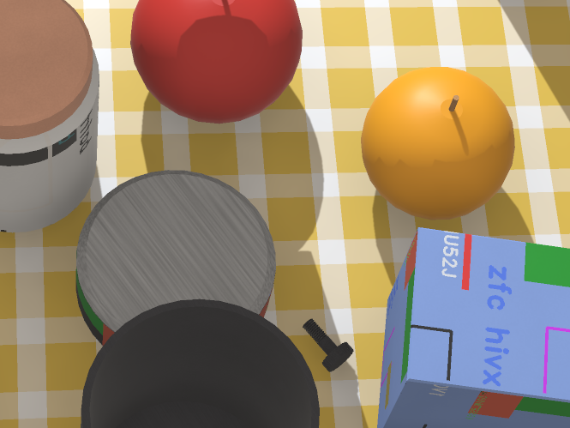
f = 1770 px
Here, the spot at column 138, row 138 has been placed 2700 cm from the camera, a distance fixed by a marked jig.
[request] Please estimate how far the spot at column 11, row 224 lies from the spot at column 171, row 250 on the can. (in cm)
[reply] 7.4 cm
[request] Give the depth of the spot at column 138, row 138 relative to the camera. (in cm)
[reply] I think there's been a mix-up: it looks like 81.2 cm, not 2700 cm.
